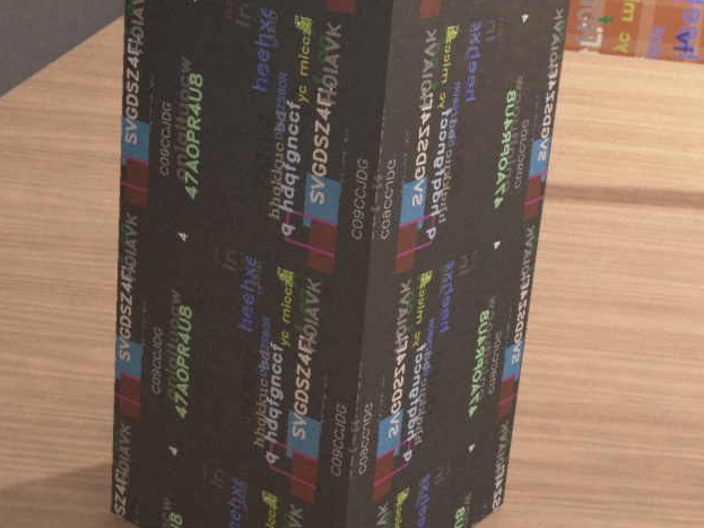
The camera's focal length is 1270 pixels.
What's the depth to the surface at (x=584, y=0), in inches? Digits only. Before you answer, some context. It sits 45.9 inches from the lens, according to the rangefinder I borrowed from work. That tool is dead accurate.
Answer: 45.9
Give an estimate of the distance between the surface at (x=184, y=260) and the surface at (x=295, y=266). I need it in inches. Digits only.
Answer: 1.5
